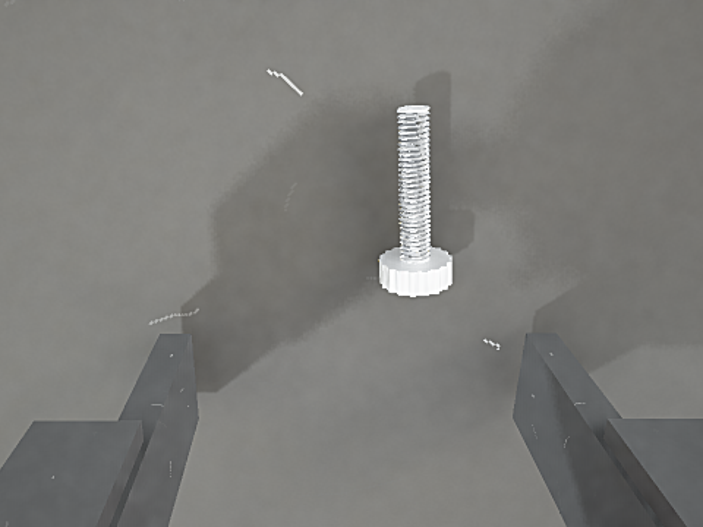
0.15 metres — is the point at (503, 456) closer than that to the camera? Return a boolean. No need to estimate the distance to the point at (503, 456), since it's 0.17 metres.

false

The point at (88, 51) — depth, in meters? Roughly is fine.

0.12 metres

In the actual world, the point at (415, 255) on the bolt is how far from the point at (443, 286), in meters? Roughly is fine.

0.01 metres

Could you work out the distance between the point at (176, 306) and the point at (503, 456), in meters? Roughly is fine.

0.1 metres

